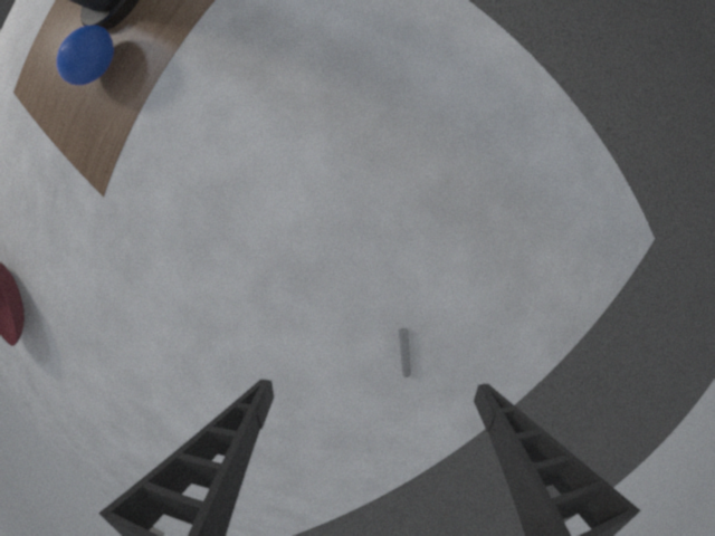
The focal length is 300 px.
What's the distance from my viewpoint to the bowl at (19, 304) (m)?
0.241
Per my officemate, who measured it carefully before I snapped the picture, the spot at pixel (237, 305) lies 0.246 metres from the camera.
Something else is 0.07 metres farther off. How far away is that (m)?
0.316
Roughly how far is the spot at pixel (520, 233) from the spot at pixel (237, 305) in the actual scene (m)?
0.247
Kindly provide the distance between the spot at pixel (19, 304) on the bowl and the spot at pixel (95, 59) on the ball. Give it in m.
0.379
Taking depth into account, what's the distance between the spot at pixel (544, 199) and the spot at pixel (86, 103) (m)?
0.447
